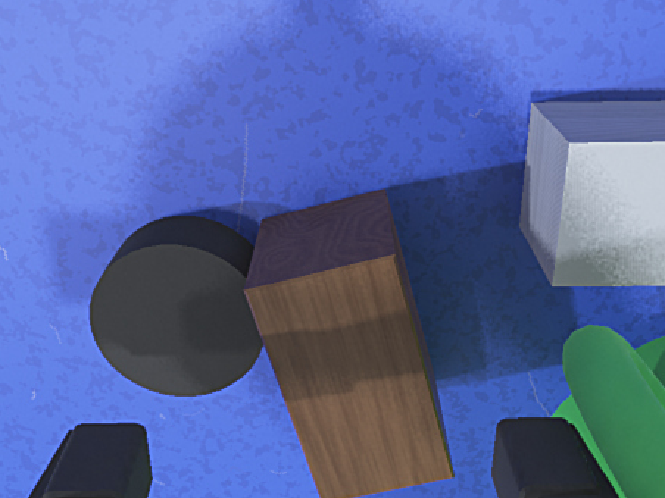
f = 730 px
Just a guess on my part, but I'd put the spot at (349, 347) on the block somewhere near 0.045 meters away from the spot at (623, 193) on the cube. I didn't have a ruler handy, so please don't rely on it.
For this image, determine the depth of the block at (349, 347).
It's about 0.12 meters away.
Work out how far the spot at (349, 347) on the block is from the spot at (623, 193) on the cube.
approx 0.049 meters
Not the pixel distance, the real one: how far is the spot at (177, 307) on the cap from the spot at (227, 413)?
~0.038 meters
